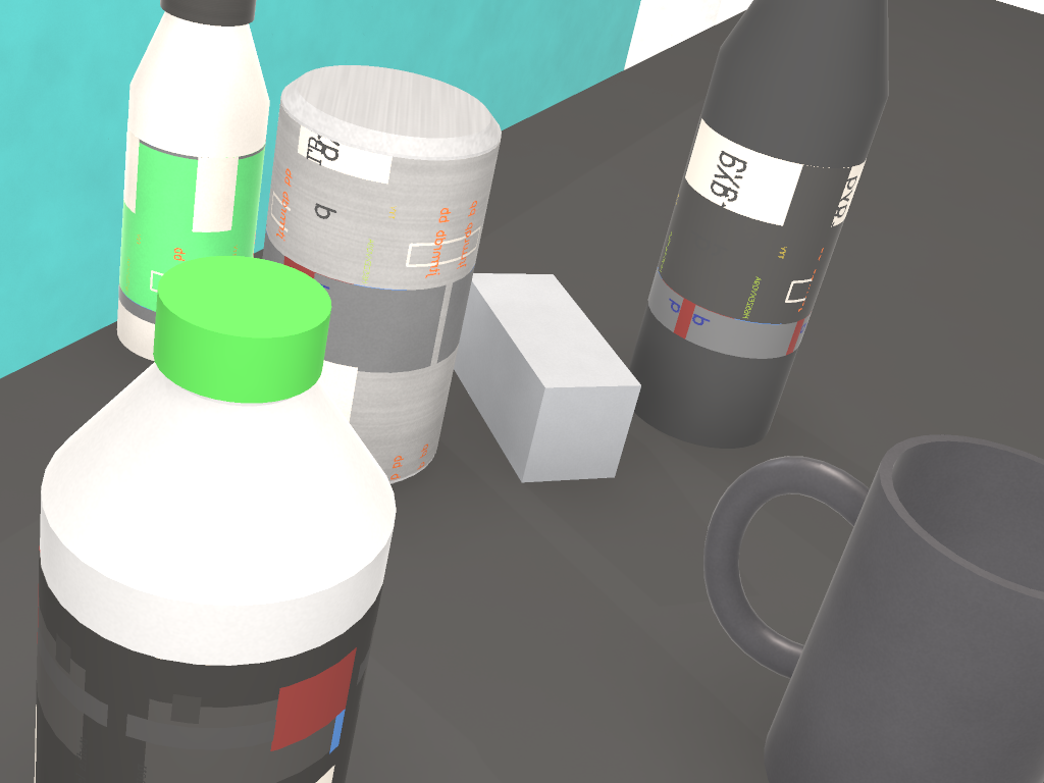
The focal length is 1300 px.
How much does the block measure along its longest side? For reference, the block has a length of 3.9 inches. 3.9 inches.
